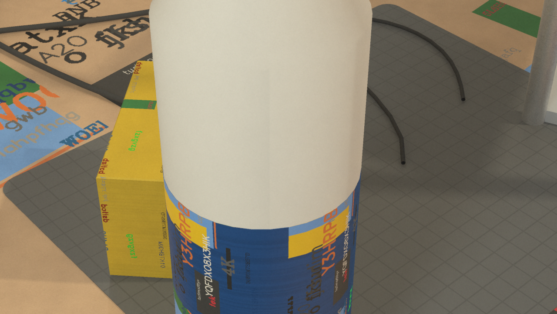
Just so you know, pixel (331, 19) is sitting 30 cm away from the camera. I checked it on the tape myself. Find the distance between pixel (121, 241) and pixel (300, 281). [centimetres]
approximately 15.7 centimeters
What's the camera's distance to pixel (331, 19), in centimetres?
30 centimeters
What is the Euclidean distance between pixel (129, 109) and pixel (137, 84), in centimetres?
approximately 2.3 centimeters
